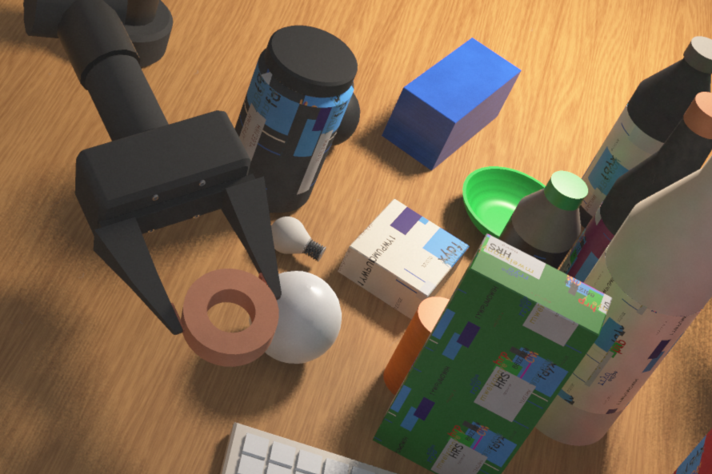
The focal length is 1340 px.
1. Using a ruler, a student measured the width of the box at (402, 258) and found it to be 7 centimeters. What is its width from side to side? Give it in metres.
0.07 meters.
